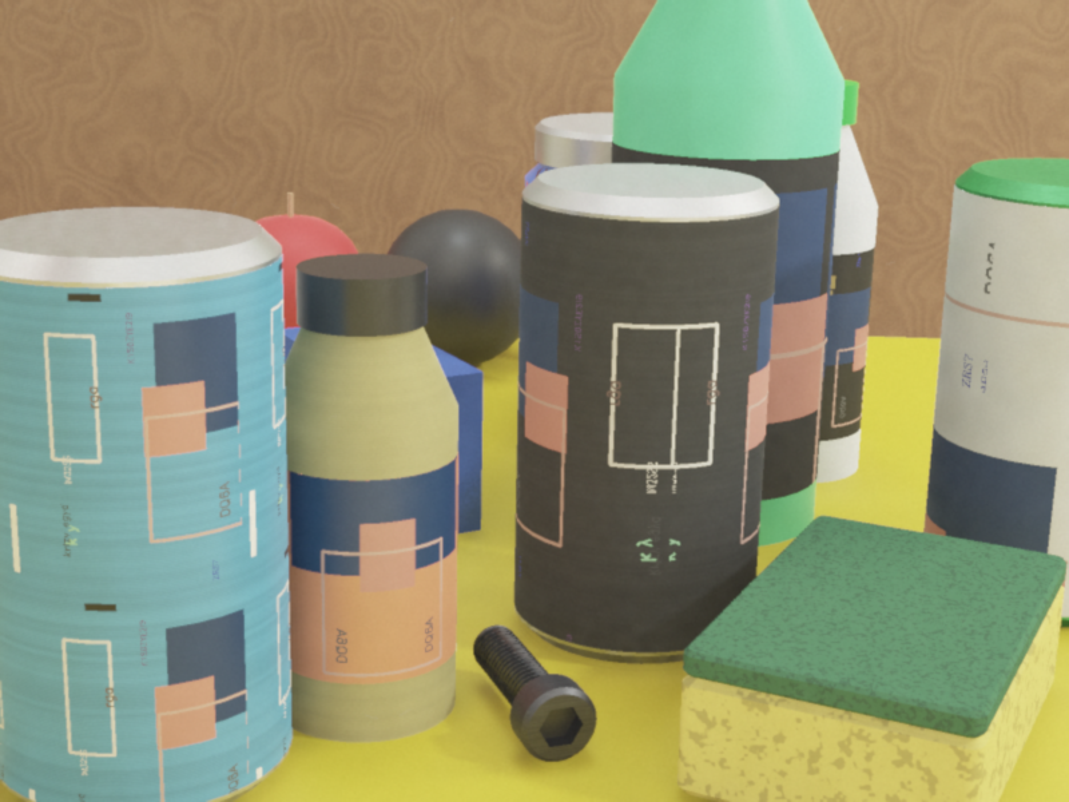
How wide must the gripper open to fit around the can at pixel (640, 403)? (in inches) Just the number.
2.5
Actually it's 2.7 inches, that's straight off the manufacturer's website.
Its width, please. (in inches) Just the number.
2.7
